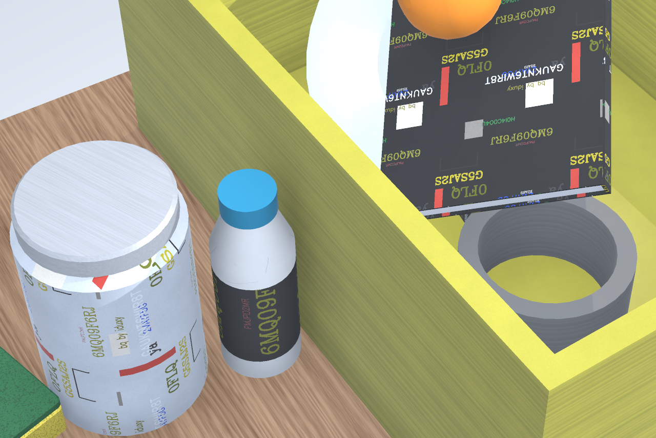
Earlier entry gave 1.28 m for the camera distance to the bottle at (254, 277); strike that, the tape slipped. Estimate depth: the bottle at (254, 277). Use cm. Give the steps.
Physical size: about 4.4 cm
Edge pixels: (213, 278), (296, 268)
Size in the image = sqrt((296 - 213)^2 + (278 - 268)^2) = 84 px
Focal length: about 1550 px
Depth = focal length * physical size / size in the image = 1550 * 4.4 / 84 = 81.2 cm
